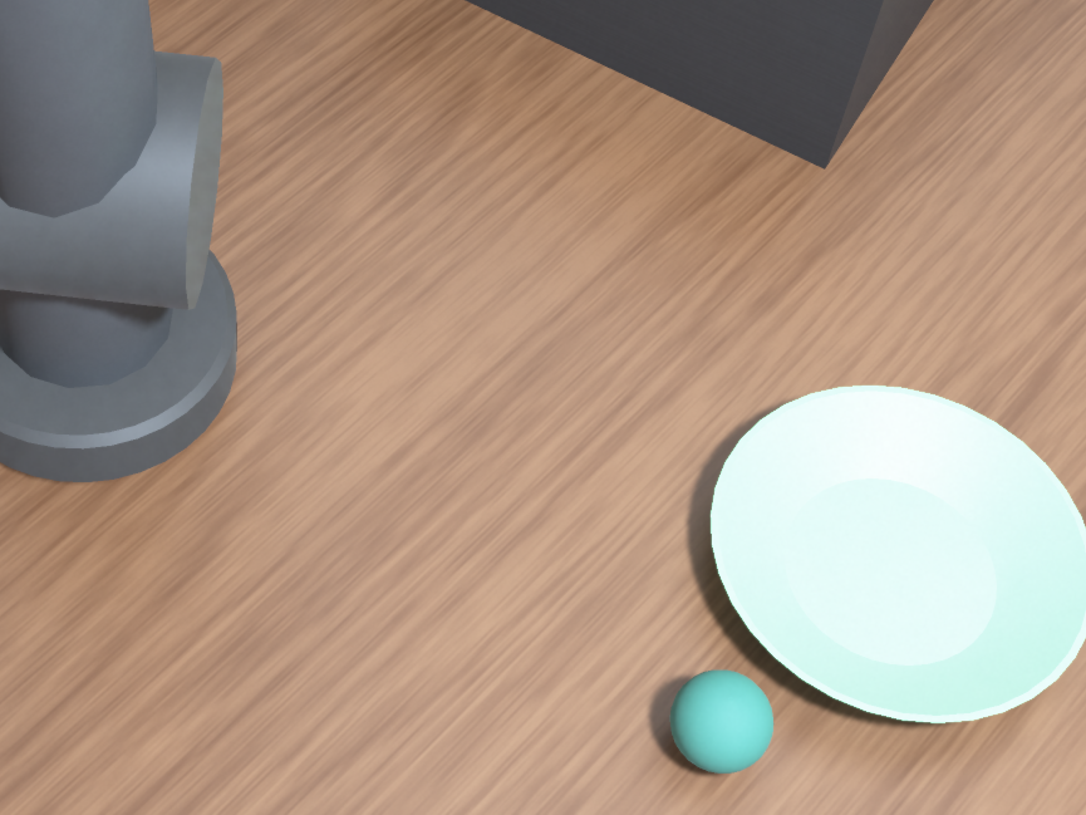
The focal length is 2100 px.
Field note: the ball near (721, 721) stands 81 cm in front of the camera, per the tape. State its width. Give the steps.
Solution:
Distance ~ 81.0 cm (as stated)
Edge pixels: (671, 721), (772, 721)
Span in pixels = 772 - 671 = 101 px
Physical span = distance * span in pixels / focal length = 81.0 * 101 / 2100 = 3.9 cm
